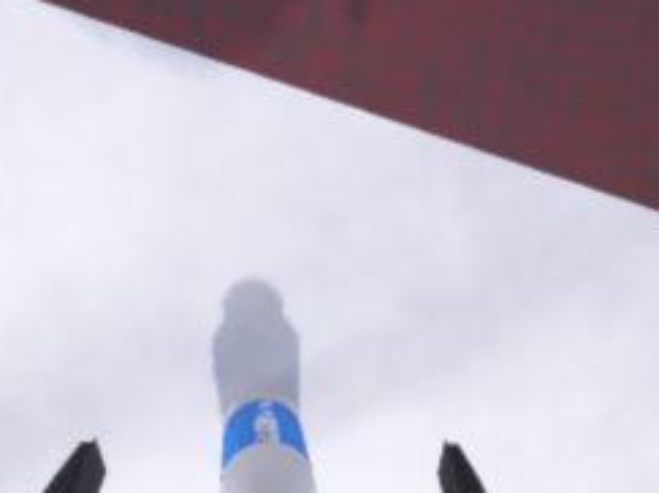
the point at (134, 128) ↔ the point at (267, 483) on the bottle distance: 19 cm
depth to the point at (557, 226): 35 cm
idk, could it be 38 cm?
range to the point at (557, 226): 35 cm
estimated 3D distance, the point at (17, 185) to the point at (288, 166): 14 cm
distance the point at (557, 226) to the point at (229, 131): 20 cm
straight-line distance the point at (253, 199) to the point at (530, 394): 22 cm
